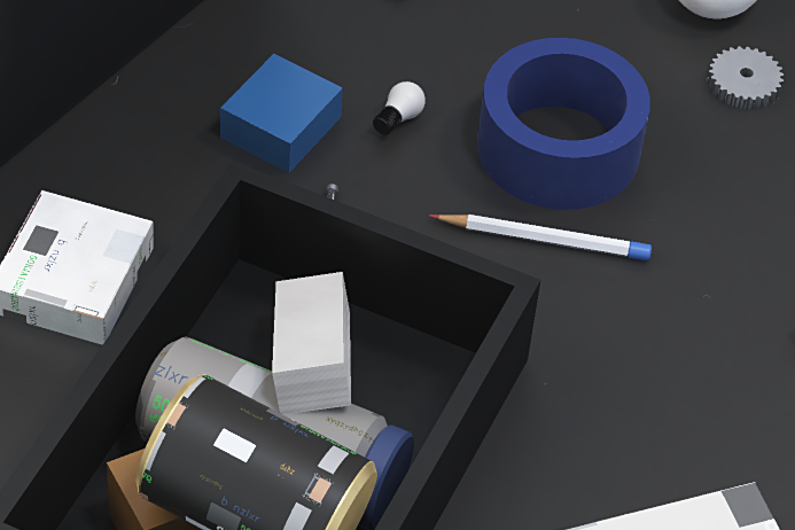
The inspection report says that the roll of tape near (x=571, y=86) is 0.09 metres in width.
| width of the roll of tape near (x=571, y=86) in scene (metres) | 0.09 |
